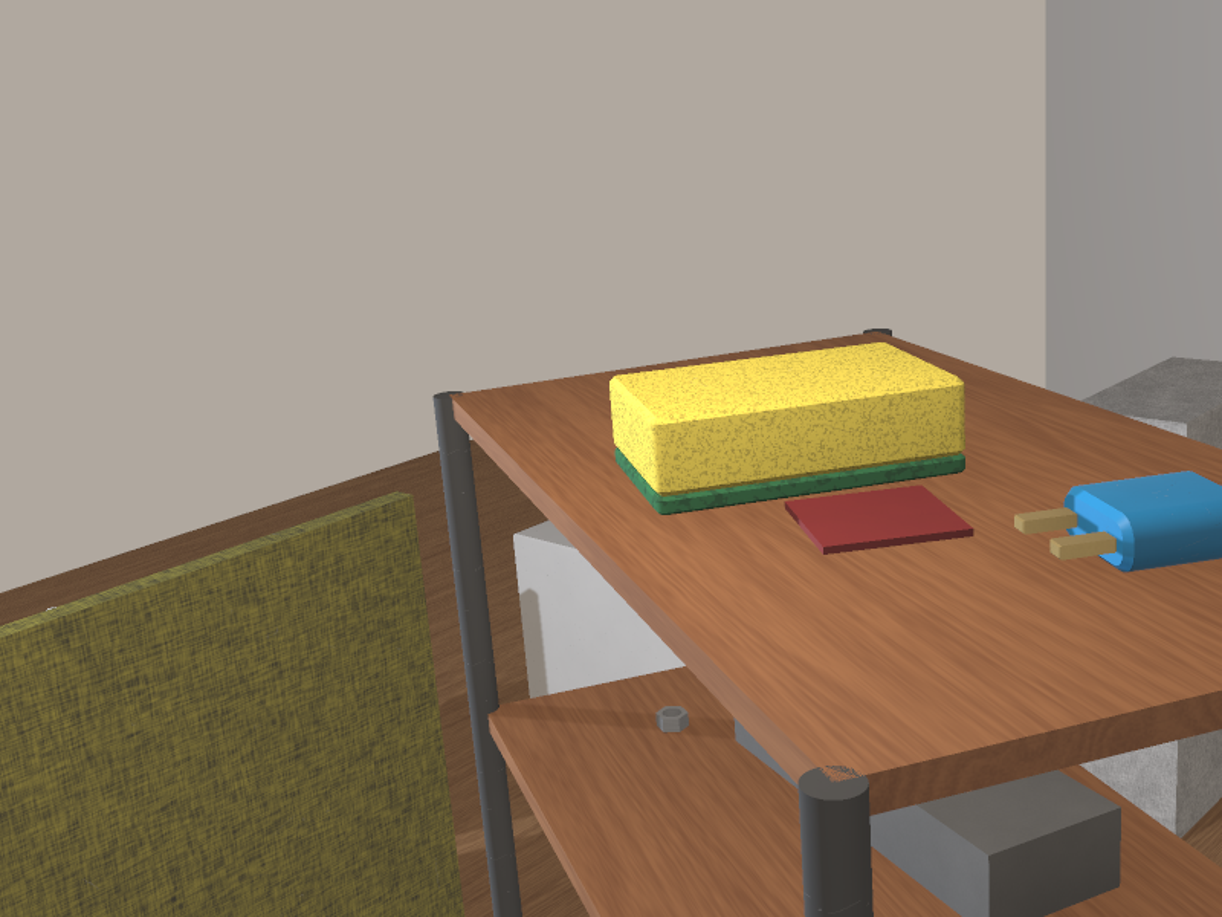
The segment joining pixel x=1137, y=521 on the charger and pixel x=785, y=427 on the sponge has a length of 0.121 m.
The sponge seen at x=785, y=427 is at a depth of 0.47 m.
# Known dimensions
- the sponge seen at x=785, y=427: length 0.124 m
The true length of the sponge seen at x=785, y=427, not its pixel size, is 0.124 m.
